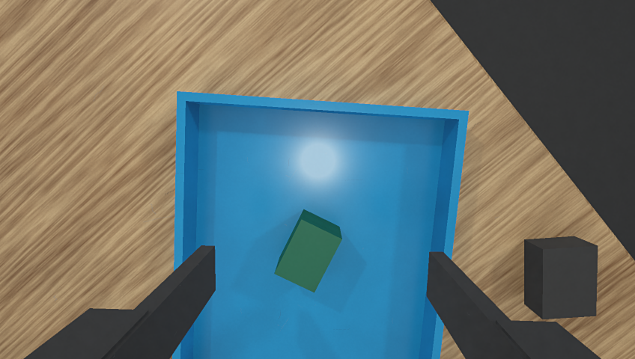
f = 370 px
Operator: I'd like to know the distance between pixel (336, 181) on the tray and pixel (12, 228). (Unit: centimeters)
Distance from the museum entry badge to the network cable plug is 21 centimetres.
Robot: 20.2
